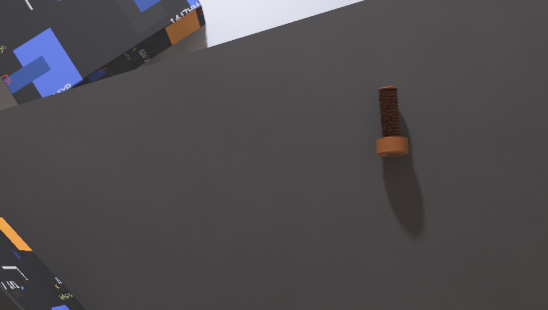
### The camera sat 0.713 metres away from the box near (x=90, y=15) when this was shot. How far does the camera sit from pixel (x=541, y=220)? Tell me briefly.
0.36 metres.

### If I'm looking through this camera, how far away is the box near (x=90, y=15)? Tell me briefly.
0.713 metres.

